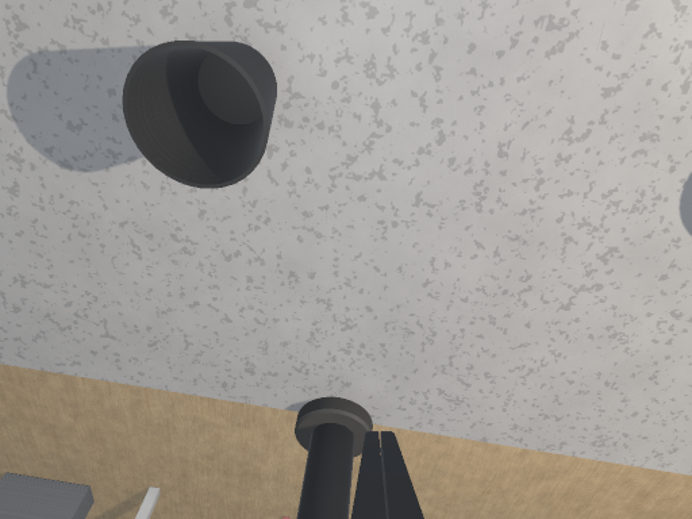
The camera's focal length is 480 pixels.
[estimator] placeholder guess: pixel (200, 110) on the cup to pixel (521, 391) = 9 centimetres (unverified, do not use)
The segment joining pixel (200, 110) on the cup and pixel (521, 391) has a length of 42 centimetres.
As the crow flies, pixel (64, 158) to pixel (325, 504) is 39 centimetres.
